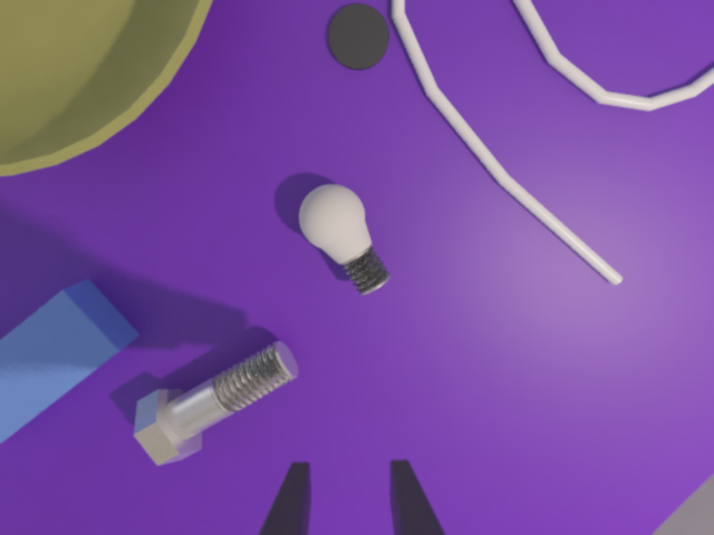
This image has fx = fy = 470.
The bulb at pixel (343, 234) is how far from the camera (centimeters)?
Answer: roughly 15.5 cm
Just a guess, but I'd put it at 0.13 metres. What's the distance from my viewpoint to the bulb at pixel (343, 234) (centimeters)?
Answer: roughly 15.5 cm
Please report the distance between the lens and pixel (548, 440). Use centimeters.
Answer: roughly 19.6 cm
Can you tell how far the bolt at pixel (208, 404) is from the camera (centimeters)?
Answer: roughly 16.8 cm
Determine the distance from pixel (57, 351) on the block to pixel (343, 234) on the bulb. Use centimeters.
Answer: roughly 11 cm
